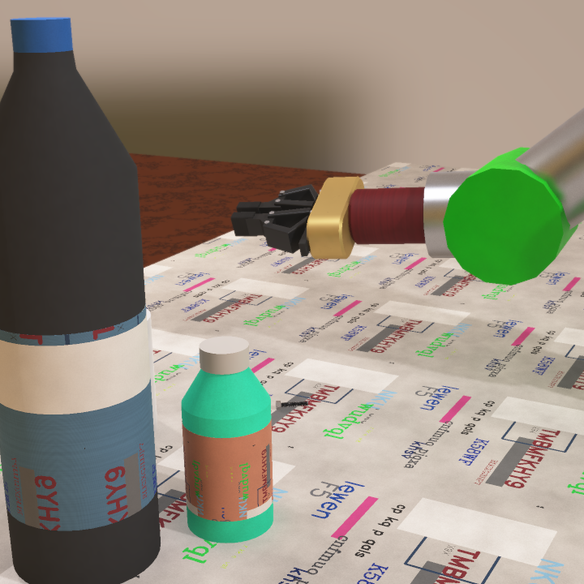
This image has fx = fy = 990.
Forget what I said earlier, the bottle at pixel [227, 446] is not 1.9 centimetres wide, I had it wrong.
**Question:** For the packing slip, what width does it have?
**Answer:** 5.3 centimetres

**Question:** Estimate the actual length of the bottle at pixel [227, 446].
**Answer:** 12.6 centimetres

